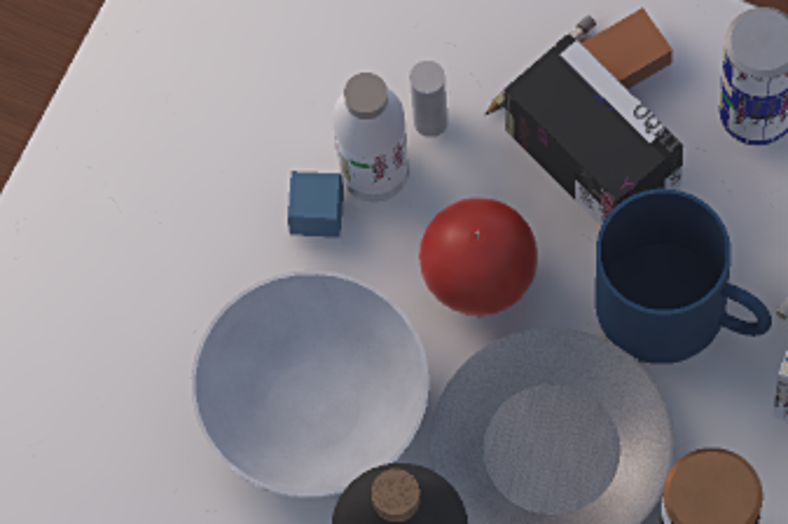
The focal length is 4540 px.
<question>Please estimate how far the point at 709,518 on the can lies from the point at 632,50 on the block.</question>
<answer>roughly 39cm</answer>
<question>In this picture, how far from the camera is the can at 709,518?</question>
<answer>roughly 301cm</answer>
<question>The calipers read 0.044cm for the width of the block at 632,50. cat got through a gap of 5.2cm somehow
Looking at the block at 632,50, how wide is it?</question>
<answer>That 0.044cm doesn't fit this picture. I'd estimate 5cm.</answer>
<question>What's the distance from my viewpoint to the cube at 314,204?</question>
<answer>roughly 321cm</answer>
